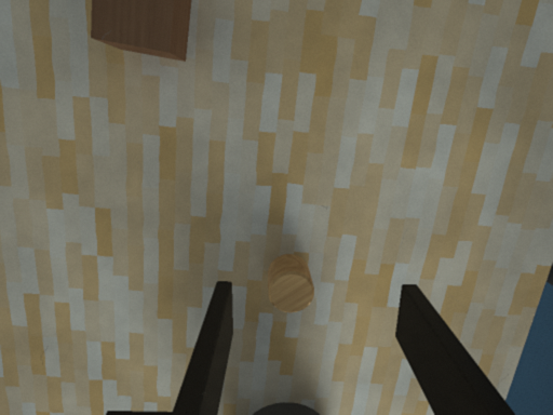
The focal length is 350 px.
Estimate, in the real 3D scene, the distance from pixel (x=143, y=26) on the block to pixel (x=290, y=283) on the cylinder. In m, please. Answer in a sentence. The Euclidean distance from pixel (x=143, y=26) on the block to pixel (x=290, y=283) on the cylinder measures 0.139 metres.
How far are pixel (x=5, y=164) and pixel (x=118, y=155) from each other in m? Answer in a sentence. The straight-line distance between pixel (x=5, y=164) and pixel (x=118, y=155) is 0.062 metres.
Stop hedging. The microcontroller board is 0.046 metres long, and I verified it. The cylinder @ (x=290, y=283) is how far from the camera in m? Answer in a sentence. The cylinder @ (x=290, y=283) has a depth from the camera of 0.191 metres.
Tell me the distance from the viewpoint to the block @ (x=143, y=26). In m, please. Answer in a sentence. Relative to the camera, the block @ (x=143, y=26) sits at a depth of 0.147 metres.
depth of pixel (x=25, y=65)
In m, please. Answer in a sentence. In camera coordinates, pixel (x=25, y=65) has a depth of 0.18 metres.
